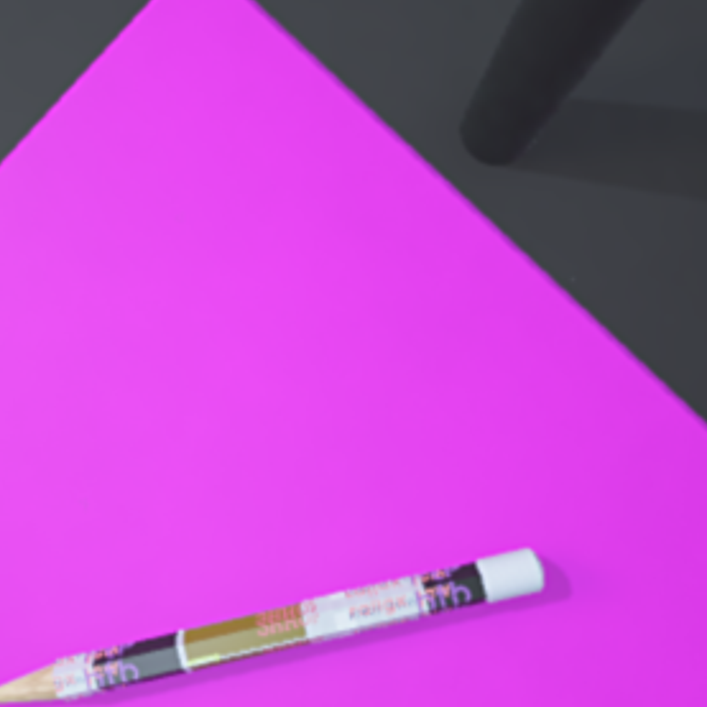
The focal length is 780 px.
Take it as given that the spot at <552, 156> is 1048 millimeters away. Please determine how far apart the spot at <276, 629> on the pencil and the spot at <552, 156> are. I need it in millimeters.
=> 955
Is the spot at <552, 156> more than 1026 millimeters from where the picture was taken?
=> Yes
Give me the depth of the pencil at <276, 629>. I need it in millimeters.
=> 187
